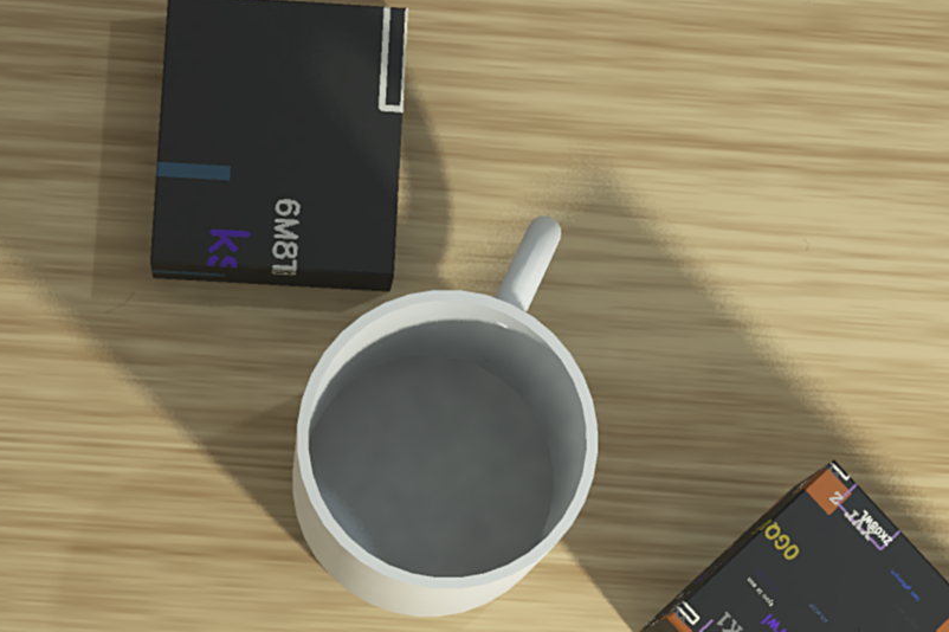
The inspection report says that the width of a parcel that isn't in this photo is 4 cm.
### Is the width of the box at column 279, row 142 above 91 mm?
no

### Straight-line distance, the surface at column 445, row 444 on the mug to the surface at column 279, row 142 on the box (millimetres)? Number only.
106

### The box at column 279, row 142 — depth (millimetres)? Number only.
970

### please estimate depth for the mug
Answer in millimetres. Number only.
983

